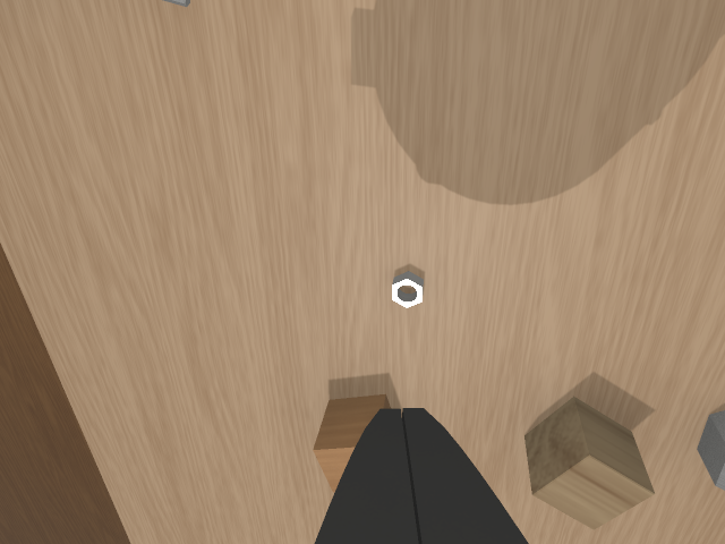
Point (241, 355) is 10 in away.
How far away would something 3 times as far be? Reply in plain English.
It works out to 30 in.

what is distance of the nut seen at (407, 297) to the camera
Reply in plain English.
It's 8.5 in away.

